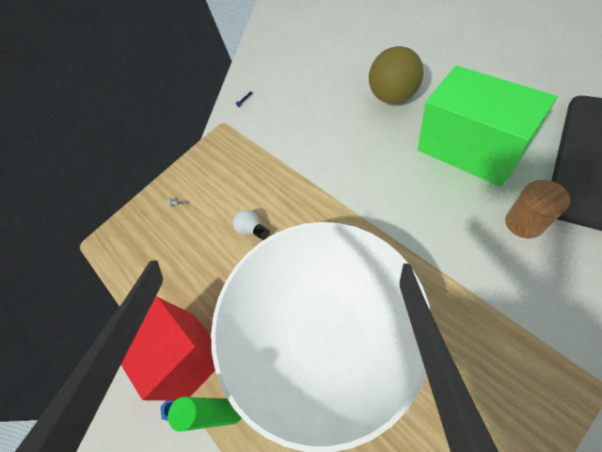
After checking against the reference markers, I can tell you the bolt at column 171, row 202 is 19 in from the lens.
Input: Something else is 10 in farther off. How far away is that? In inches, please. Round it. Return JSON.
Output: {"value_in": 29}
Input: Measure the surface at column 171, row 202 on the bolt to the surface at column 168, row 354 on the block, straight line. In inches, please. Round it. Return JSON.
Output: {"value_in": 9}
